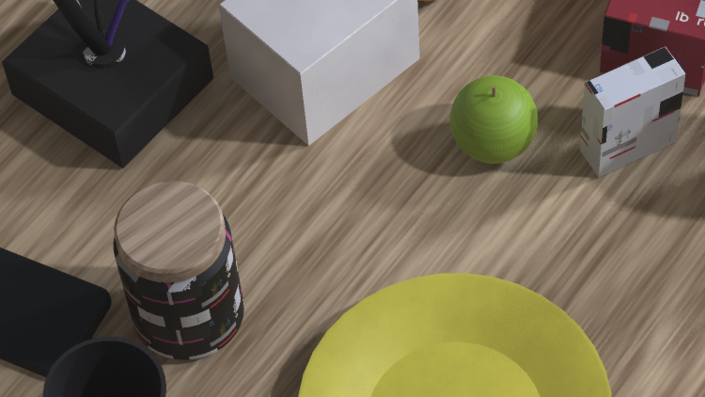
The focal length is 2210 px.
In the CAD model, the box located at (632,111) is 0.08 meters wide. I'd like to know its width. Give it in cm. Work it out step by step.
True span ≈ 8.0 cm (your figure)
So the width is 8.0 cm.
